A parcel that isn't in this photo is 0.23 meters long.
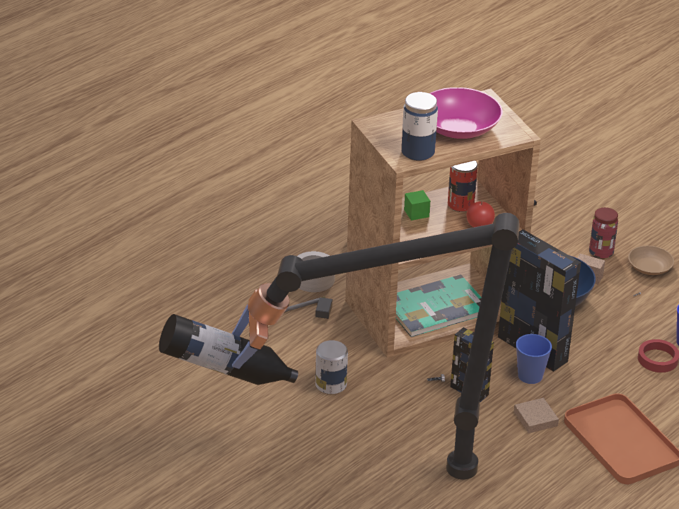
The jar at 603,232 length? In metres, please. 0.14 meters.
